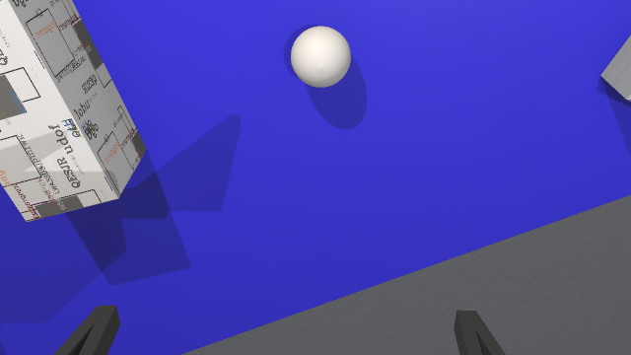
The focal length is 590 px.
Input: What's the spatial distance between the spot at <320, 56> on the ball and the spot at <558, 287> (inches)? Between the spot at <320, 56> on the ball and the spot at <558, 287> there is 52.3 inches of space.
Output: 52.3 inches
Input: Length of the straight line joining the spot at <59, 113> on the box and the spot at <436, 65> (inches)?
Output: 8.2 inches
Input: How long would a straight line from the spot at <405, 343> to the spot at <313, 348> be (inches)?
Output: 9.7 inches
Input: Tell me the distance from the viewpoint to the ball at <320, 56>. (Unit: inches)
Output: 12.2 inches
